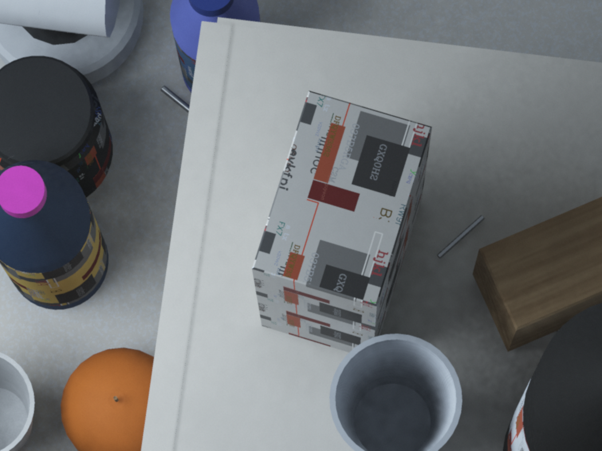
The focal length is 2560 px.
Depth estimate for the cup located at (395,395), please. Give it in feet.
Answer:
4.6 ft.
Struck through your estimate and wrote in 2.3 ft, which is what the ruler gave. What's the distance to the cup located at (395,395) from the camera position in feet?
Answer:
2.3 ft.
